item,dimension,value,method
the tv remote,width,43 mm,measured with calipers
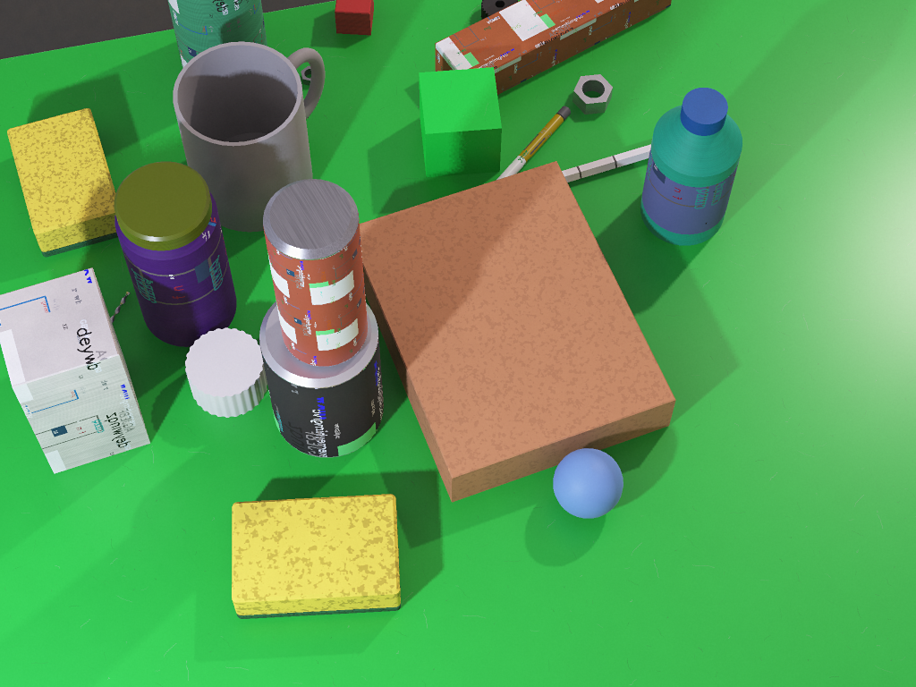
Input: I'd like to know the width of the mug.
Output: around 91 mm
